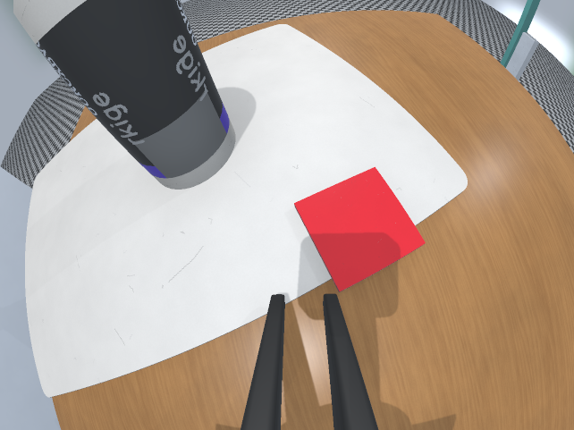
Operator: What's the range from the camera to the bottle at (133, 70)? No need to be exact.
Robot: 7 cm
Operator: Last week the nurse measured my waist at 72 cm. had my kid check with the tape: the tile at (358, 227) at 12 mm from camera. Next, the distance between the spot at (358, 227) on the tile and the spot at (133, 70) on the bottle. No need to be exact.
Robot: 13 cm
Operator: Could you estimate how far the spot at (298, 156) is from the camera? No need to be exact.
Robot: 15 cm
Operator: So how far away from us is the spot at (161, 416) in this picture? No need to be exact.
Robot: 10 cm
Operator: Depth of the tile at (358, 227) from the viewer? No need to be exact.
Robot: 12 mm can't be right. It looks like about 12 cm.
